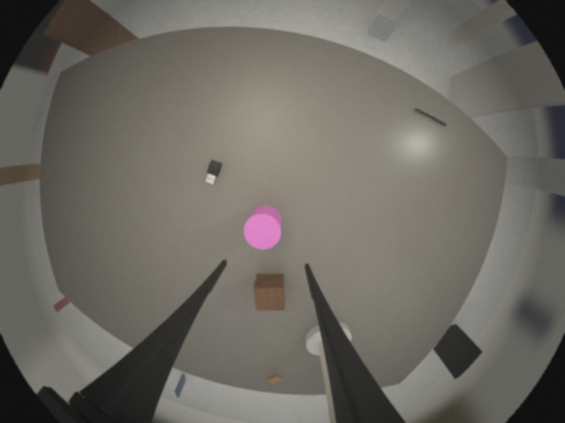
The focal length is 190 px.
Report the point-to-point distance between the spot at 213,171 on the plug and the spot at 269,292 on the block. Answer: 182 millimeters
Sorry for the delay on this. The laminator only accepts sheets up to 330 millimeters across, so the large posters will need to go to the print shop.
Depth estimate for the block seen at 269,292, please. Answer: 244 millimeters
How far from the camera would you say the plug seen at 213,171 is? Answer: 245 millimeters
